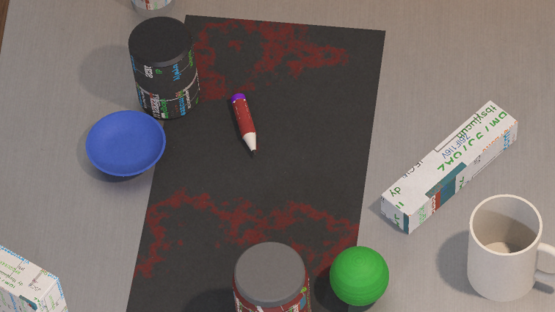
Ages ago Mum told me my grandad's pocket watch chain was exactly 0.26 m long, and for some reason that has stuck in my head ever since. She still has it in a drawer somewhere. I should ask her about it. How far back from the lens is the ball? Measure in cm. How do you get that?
Real size ≈ 6.5 cm
Endpoints: (329, 276), (388, 276)
Size in the image = 388 − 329 = 59 px
Focal length ≈ 1960 px
Distance = focal length × real size ÷ size in the image = 1960 × 6.5 ÷ 59 = 215.9 cm
